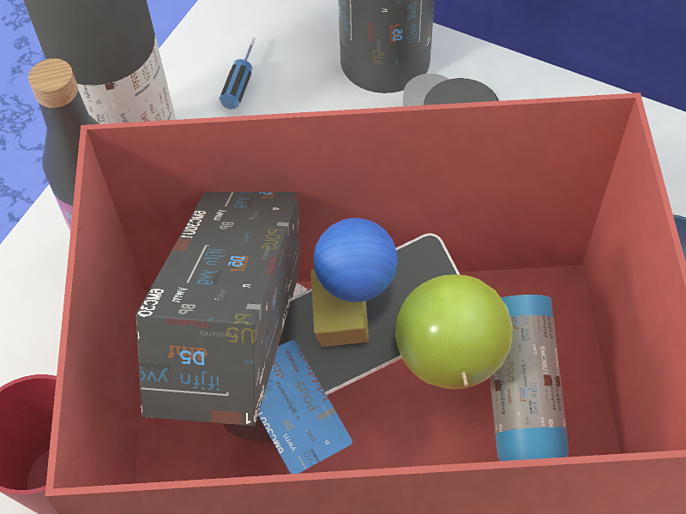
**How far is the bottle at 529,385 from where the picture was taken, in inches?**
I'd estimate 29.2 inches.

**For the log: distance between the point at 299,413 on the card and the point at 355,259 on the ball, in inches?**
Estimated: 5 inches.

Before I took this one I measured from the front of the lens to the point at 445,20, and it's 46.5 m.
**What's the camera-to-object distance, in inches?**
46.5 m can't be right. It looks like about 46.5 inches.

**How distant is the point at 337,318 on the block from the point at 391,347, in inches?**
Looks like 2.2 inches.

